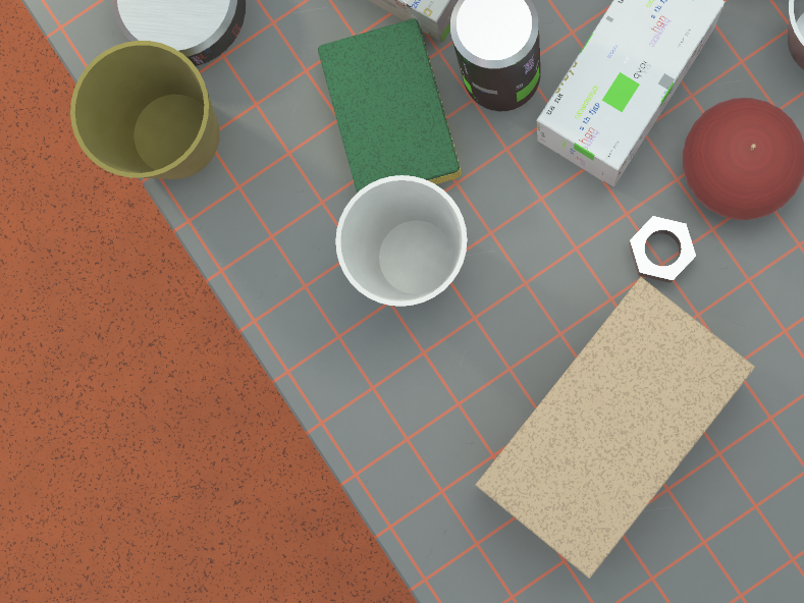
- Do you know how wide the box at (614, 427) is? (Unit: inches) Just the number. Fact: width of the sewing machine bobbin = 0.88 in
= 3.4
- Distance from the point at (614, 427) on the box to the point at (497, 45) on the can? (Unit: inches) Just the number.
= 9.5
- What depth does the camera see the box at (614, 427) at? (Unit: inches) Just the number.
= 35
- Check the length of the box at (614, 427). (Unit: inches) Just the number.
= 6.3
